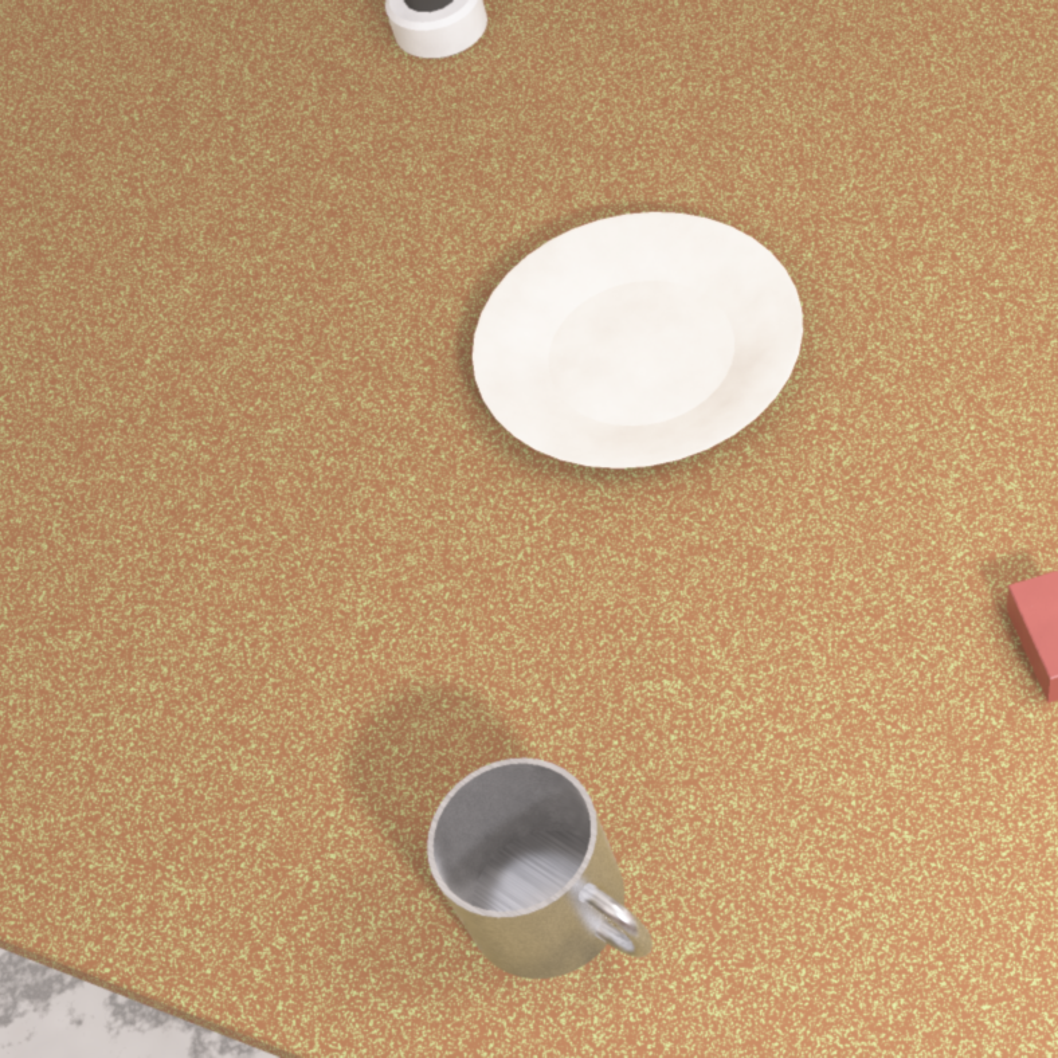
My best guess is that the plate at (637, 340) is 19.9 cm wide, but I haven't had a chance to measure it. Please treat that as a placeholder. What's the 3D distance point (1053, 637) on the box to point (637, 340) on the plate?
Straight line: 36.2 cm.
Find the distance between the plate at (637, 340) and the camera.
115.9 cm or so.
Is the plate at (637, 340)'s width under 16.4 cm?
nope
